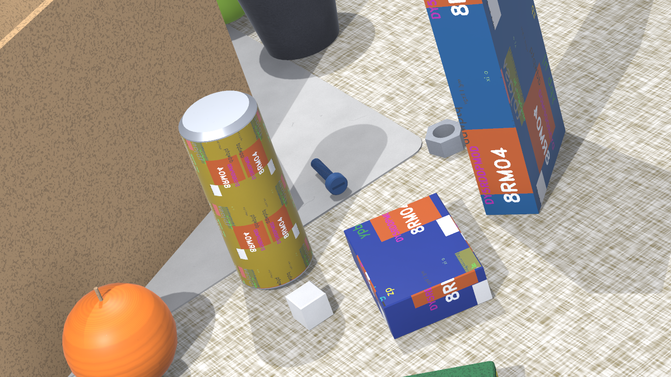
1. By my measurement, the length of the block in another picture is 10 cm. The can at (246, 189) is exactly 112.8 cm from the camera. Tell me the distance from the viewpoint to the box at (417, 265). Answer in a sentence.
The depth is 111.4 cm.
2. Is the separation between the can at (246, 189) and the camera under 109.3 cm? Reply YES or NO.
NO
